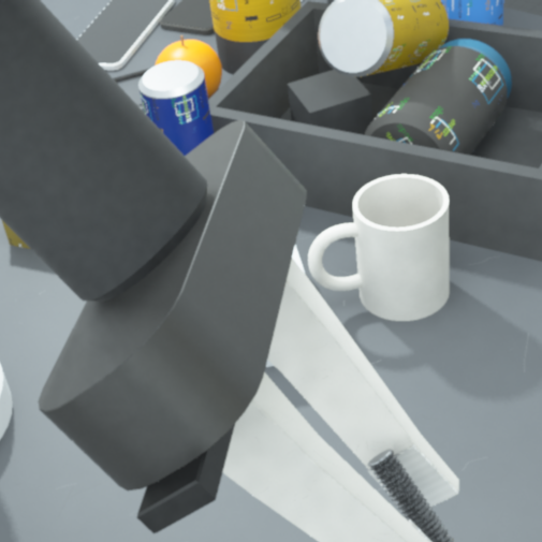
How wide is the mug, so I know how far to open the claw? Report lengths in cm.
9.6 cm
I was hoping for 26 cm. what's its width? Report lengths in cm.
9.6 cm
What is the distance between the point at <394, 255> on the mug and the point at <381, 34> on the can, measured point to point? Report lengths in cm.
20.7 cm
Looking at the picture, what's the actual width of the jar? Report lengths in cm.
7.7 cm
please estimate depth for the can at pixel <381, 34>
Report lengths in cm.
91.8 cm
